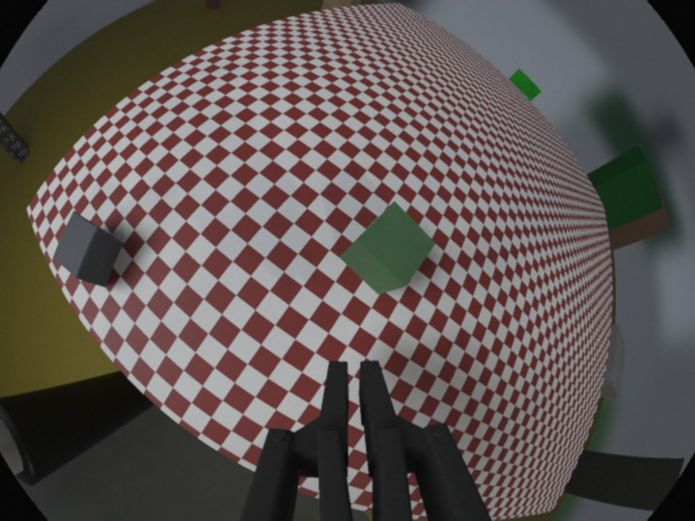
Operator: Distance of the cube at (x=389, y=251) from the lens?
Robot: Depth: 13.5 cm.
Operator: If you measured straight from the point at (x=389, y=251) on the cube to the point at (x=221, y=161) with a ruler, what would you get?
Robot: My estimate is 13.7 cm.
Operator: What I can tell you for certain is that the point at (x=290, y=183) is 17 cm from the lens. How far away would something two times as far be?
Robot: That comes to 34 cm.
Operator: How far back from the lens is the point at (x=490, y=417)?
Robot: 17.2 cm.
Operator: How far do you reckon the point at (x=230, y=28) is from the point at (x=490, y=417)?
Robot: Straight line: 293.1 cm.
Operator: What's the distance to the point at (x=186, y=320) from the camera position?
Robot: 12.7 cm from the camera.
